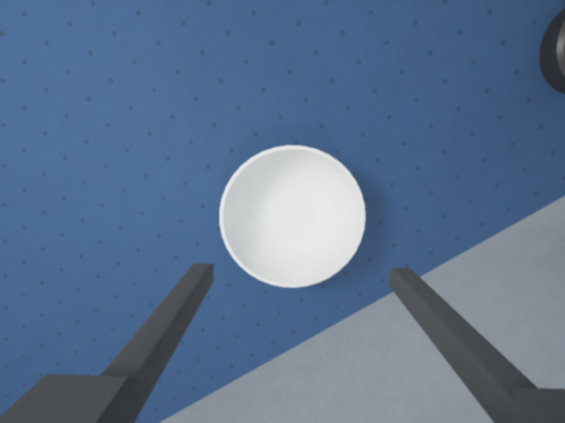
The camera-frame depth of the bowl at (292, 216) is 11.3 inches.
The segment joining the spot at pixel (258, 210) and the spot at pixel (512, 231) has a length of 54.5 inches.
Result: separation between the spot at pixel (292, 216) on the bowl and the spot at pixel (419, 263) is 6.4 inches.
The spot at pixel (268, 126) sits 10.7 inches from the camera.
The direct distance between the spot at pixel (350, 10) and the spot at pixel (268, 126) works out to 5.4 inches.
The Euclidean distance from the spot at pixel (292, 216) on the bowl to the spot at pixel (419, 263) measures 6.4 inches.
